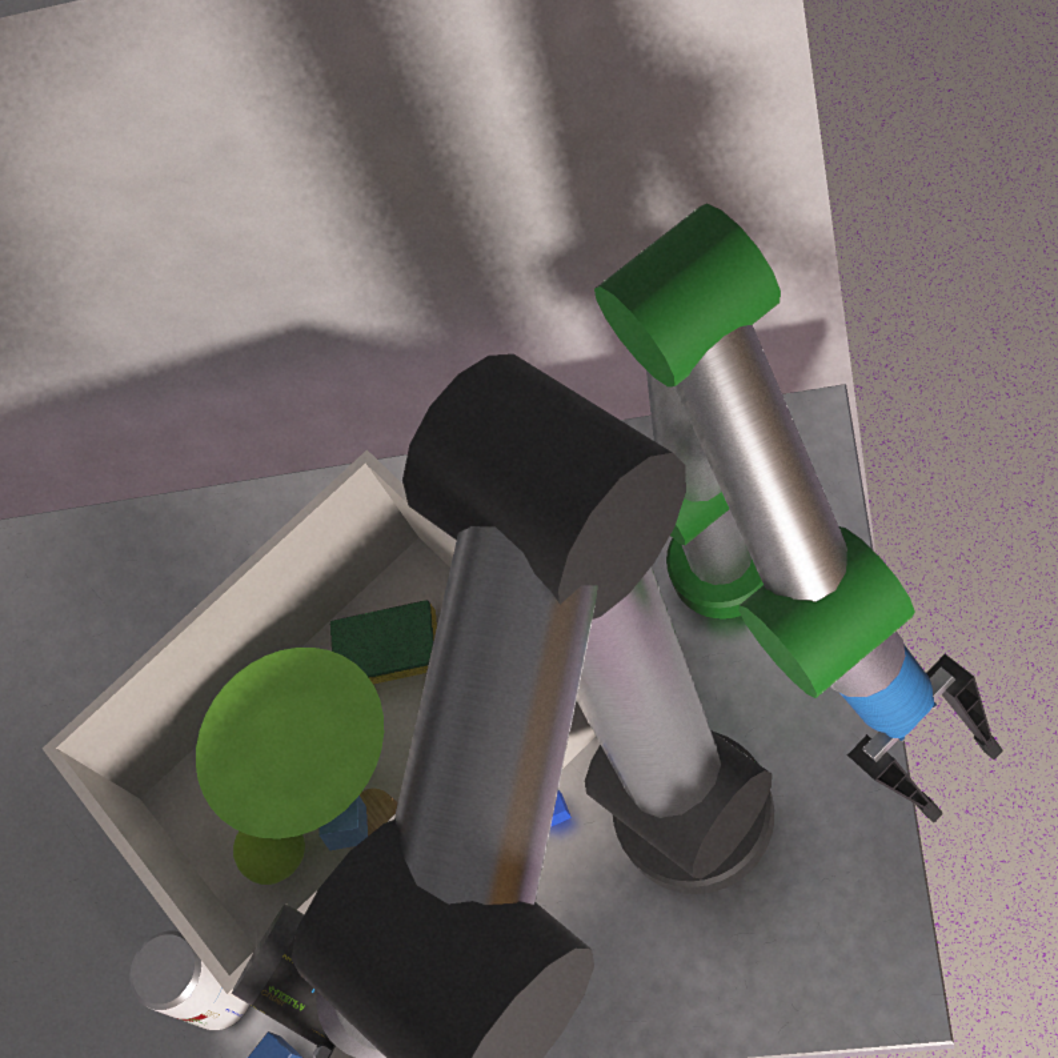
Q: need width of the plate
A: Roughly 0.18m.
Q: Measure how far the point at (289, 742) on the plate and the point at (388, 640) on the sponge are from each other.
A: Approximately 0.15m.
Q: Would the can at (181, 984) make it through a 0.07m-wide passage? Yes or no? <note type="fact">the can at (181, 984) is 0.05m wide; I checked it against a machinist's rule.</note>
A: yes
